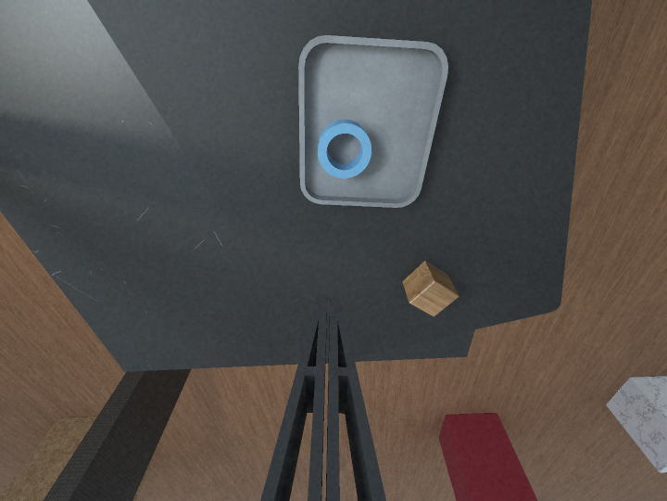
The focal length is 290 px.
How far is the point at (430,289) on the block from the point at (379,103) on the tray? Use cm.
19.7 cm
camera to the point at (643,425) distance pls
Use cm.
174.3 cm
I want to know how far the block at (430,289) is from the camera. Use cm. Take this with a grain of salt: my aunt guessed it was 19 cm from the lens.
32.4 cm
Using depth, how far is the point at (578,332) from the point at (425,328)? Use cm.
170.4 cm
